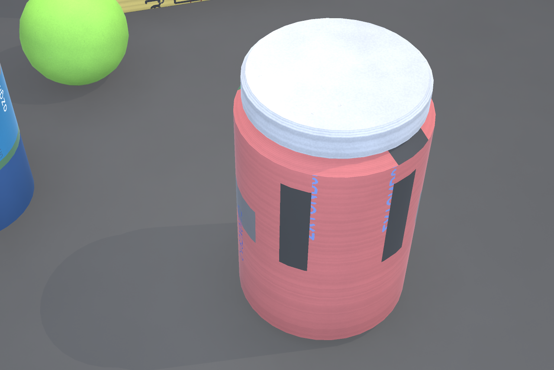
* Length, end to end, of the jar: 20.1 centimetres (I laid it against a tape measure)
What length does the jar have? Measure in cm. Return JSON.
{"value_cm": 20.1}

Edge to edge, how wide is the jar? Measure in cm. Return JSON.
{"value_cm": 10.9}

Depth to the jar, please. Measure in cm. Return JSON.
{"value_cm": 41.3}

